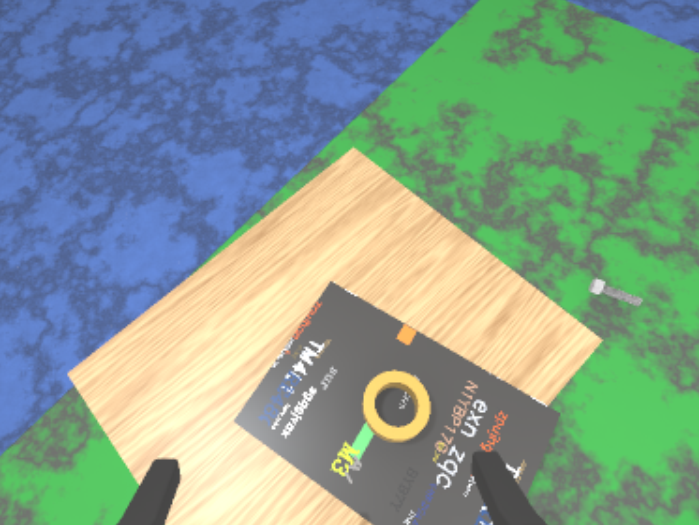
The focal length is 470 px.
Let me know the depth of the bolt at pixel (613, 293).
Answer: 42.3 cm.
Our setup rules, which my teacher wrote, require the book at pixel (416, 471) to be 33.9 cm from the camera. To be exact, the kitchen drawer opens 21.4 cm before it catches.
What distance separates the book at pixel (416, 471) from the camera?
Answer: It's roughly 35.2 cm from the lens.
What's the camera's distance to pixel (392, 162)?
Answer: 49.6 cm, roughly.
